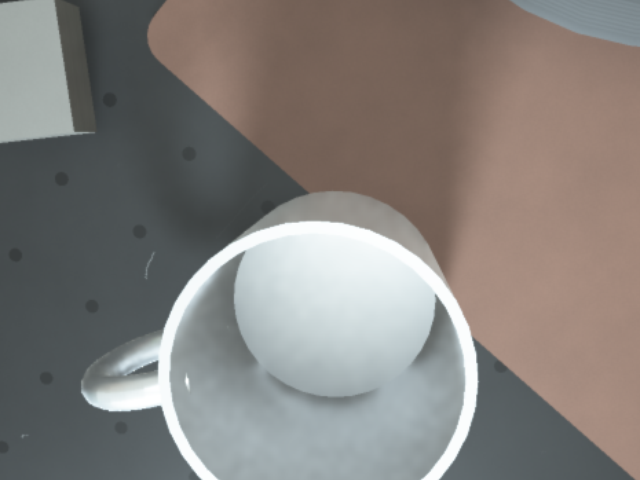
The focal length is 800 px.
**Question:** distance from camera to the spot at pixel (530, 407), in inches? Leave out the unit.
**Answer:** 12.3

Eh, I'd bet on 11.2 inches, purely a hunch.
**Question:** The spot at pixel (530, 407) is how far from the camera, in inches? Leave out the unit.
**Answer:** 12.3

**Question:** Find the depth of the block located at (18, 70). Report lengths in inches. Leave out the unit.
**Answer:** 11.1

